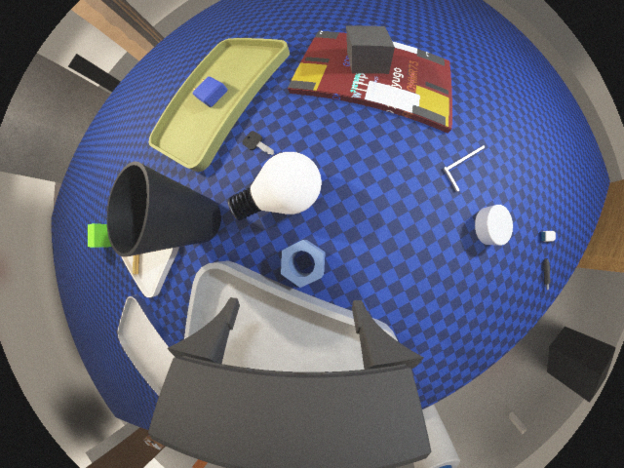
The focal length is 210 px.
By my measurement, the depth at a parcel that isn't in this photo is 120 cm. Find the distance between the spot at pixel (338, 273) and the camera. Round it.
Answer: Roughly 20 cm.
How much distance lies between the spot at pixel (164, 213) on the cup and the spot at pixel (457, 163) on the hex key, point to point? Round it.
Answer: Somewhere around 28 cm.
